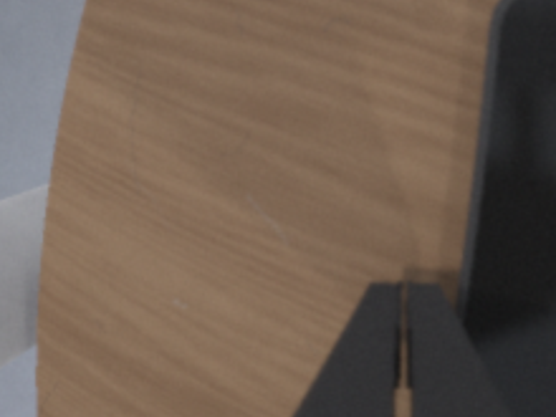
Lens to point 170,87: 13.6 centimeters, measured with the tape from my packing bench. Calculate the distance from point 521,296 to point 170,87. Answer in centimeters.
9.6 cm
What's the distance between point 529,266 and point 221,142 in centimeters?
7.6 cm
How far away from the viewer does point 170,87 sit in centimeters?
13.6 cm
